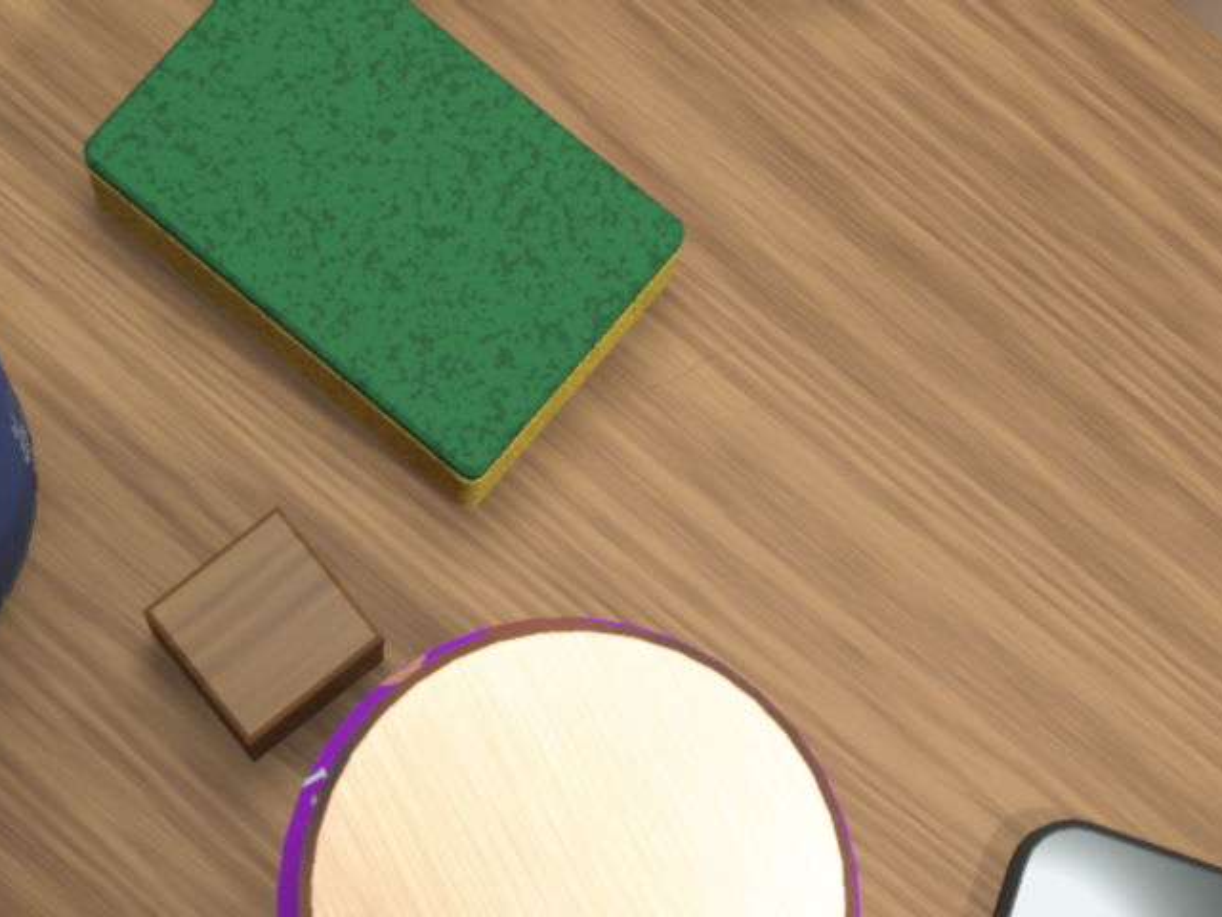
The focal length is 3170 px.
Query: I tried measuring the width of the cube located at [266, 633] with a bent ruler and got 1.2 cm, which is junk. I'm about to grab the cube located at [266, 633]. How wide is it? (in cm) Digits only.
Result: 3
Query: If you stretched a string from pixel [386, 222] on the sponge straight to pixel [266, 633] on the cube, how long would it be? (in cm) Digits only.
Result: 7.4
